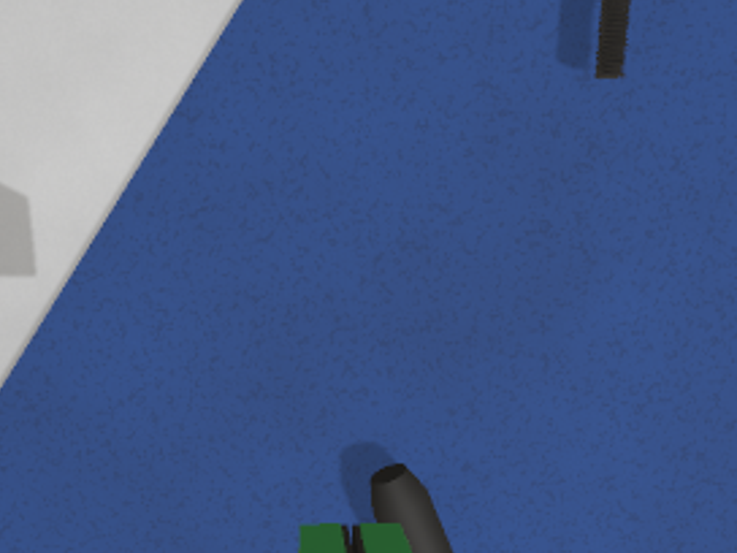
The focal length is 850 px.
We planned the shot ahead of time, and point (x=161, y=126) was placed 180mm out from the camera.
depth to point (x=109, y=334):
183mm
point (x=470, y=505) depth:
200mm
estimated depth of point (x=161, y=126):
180mm
